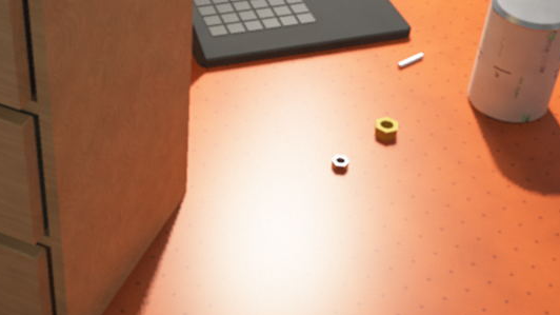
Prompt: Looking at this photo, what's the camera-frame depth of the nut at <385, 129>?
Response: 91.5 centimeters

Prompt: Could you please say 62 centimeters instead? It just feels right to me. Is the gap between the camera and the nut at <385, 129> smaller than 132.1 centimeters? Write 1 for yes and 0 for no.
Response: 1

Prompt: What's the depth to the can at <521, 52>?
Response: 89.7 centimeters

